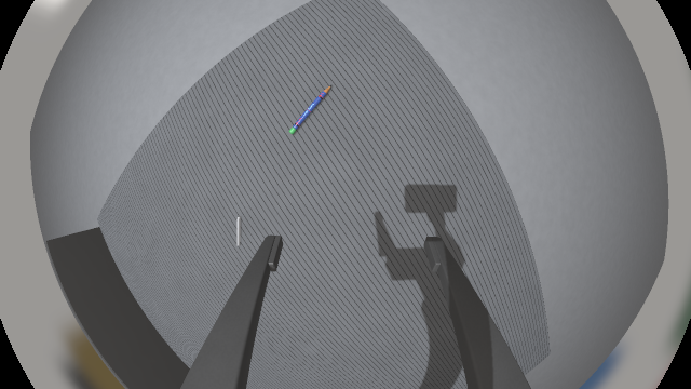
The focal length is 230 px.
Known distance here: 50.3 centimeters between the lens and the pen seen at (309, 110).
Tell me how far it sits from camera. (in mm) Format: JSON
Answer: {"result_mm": 503}
